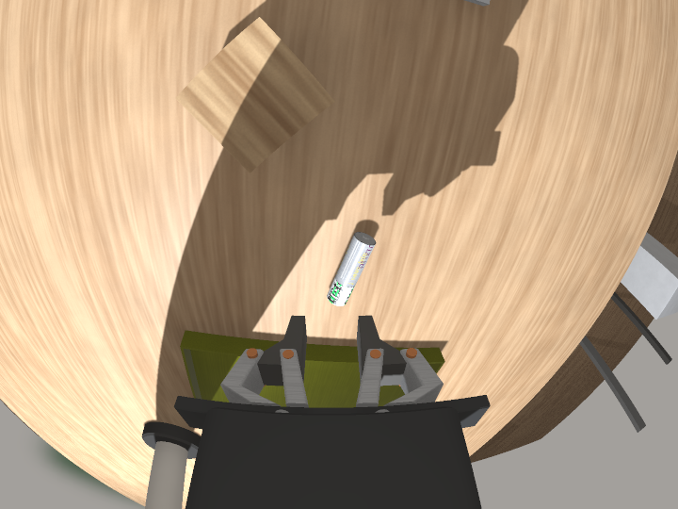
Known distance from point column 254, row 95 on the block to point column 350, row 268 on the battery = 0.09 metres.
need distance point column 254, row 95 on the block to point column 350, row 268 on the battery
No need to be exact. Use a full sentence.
A string stretched from point column 254, row 95 on the block to point column 350, row 268 on the battery would measure 0.09 metres.
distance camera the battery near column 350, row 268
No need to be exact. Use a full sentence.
The battery near column 350, row 268 is at a depth of 0.14 metres.
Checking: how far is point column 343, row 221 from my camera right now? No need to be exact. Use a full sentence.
The distance between the lens and point column 343, row 221 is 0.14 metres.
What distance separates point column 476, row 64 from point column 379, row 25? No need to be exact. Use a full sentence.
Between point column 476, row 64 and point column 379, row 25, the distance is 0.05 metres.
